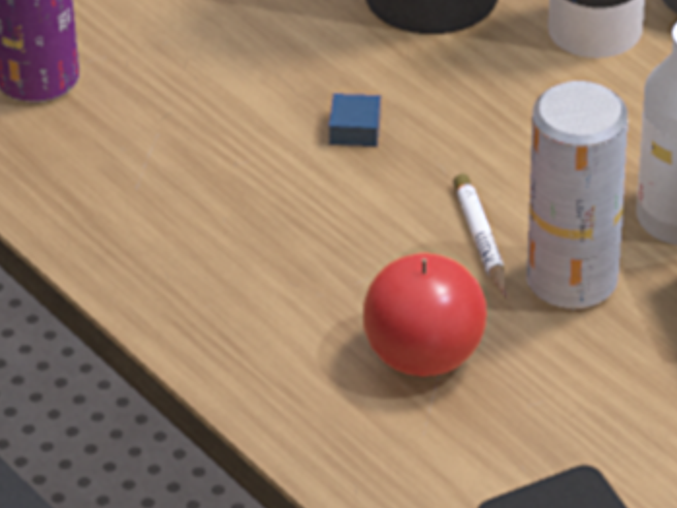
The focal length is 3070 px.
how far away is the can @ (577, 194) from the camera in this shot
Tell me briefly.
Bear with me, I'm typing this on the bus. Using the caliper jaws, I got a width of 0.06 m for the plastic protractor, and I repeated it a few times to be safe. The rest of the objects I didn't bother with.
Measured from the camera, the can @ (577, 194) is 1.7 m away.
